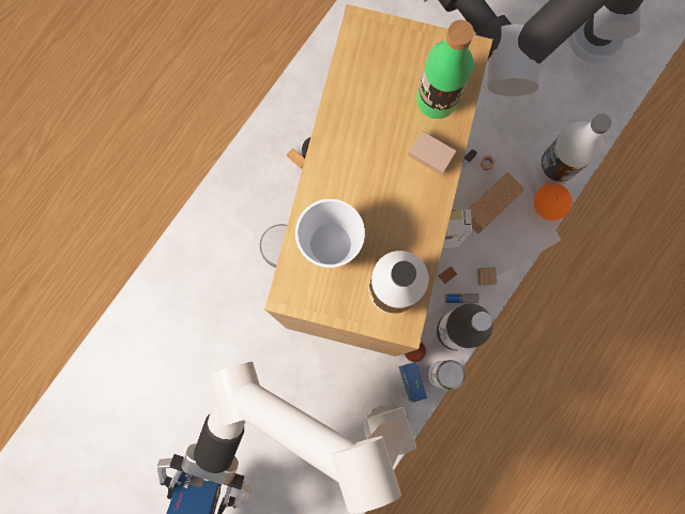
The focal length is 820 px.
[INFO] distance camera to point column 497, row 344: 222 centimeters
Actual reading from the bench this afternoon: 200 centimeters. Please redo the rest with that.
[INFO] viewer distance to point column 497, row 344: 200 centimeters
